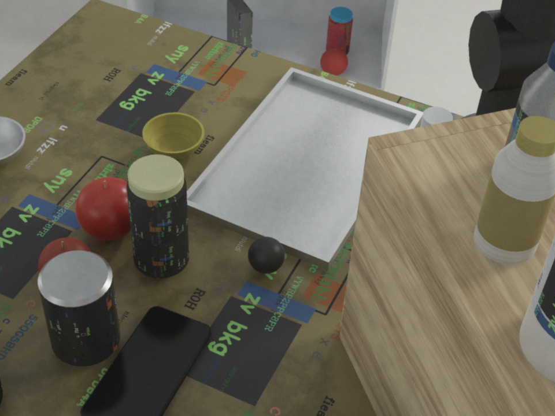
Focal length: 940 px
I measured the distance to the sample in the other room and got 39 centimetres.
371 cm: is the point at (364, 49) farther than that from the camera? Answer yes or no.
No.
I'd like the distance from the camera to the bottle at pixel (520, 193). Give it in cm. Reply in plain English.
The camera is separated from the bottle at pixel (520, 193) by 68.4 cm.
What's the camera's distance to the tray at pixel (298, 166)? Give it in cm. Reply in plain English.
The camera sees the tray at pixel (298, 166) at a depth of 121.5 cm.
